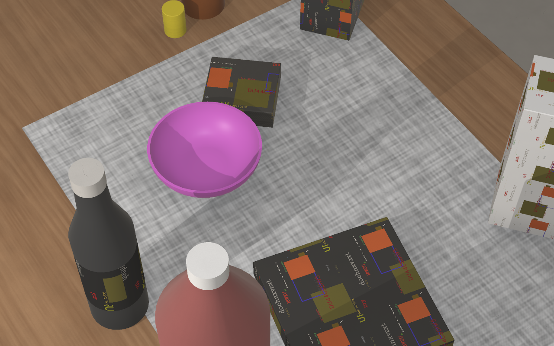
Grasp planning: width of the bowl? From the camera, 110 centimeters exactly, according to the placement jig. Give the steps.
Distance: about 110.0 cm (your figure)
Endpoints: (147, 149), (261, 149)
Size in the image = 261 - 147 = 114 px
Focal length: about 1020 px
Real size = distance * size in the image / focal length = 110.0 * 114 / 1020 = 12.3 cm
